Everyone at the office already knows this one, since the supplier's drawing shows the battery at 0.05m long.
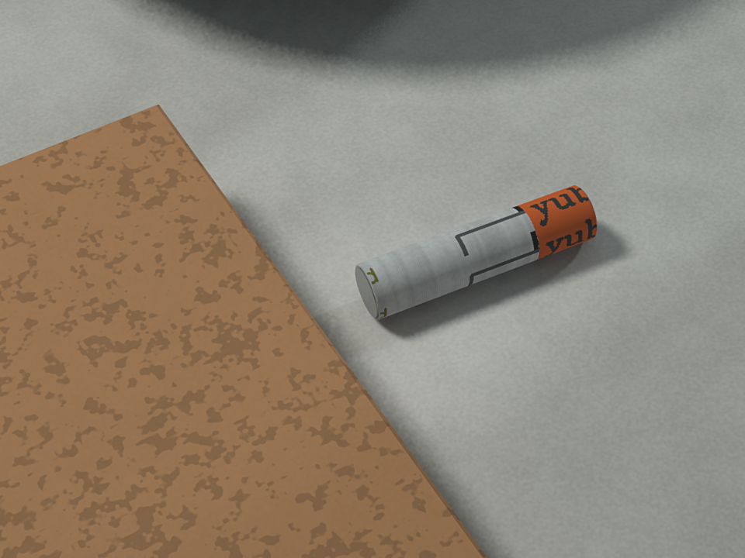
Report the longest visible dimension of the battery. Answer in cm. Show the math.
Physical span ~ 5.0 cm (given)
So the length is 5.0 cm.
